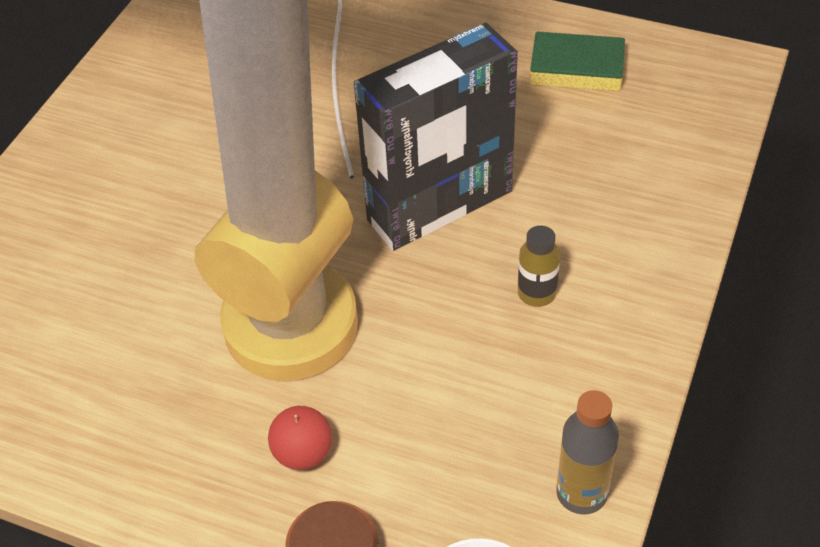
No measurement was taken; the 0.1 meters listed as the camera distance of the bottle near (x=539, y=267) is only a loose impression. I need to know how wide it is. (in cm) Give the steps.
Distance from the camera ≈ 125.9 cm
Edges: (519, 264), (558, 267)
Size in the image = √((558 − 519)² + (267 − 264)²) = 39 px
Focal length ≈ 1200 px
Actual size = distance from the camera × size in the image / focal length = 125.9 × 39 / 1200 = 4.1 cm
